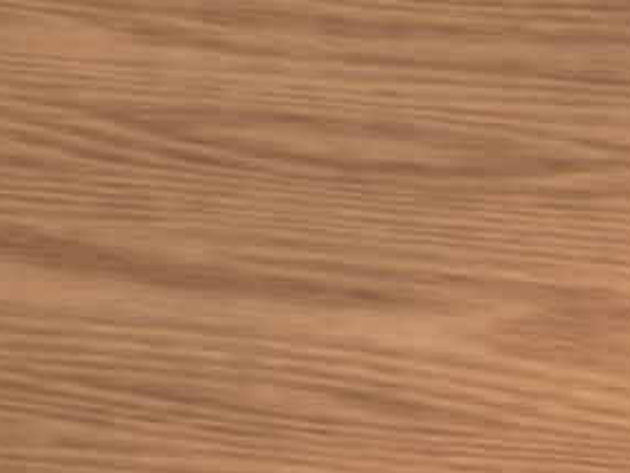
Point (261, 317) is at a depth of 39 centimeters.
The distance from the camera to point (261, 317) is 39 centimeters.
